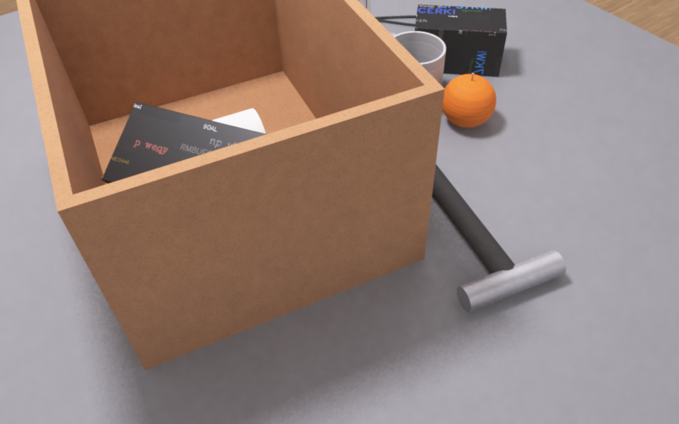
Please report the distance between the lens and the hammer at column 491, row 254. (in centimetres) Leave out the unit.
61.8

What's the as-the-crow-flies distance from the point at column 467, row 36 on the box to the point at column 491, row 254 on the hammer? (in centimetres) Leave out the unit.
34.8

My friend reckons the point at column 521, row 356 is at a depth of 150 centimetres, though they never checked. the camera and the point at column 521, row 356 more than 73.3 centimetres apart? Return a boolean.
False

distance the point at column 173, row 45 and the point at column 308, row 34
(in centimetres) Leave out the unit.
19.1

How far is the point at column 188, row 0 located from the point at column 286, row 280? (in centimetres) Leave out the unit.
39.9

